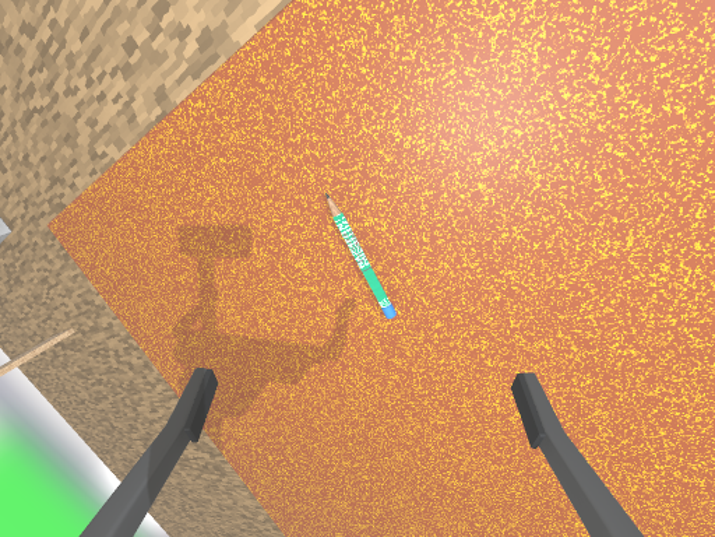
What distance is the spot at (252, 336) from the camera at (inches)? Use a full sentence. The distance from the camera to the spot at (252, 336) is 16.6 inches.
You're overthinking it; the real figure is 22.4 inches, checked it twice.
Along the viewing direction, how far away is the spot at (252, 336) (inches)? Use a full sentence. Seen from the camera, the spot at (252, 336) lies at a depth of 22.4 inches.
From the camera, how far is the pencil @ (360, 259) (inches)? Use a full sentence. The camera is separated from the pencil @ (360, 259) by 15.8 inches.
